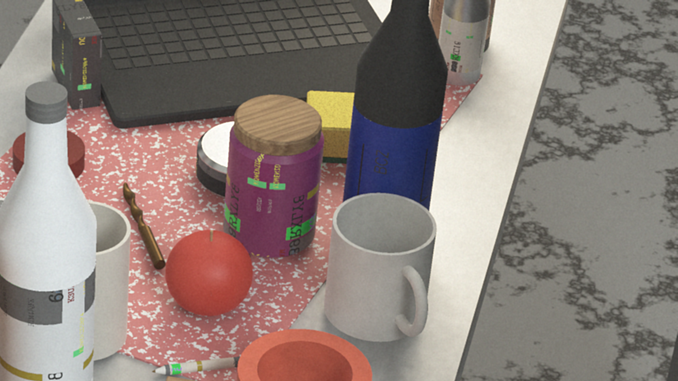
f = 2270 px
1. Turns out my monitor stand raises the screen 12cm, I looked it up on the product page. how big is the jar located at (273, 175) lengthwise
14cm
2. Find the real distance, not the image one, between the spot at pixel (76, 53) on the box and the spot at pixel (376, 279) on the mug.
42cm
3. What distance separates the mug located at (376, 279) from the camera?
187cm
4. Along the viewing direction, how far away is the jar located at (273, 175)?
192cm
